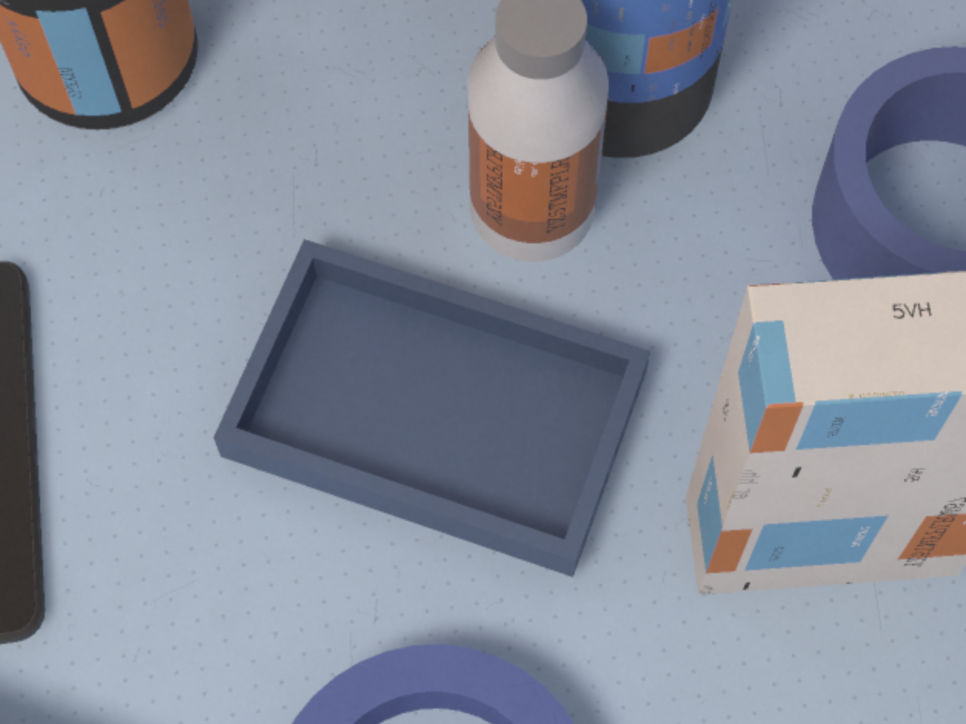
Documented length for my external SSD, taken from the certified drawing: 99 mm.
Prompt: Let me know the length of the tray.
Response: Around 136 mm, longest side.

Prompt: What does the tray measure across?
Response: I'd put it at 88 mm.

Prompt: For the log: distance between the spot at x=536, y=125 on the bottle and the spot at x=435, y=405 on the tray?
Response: Close to 116 mm.

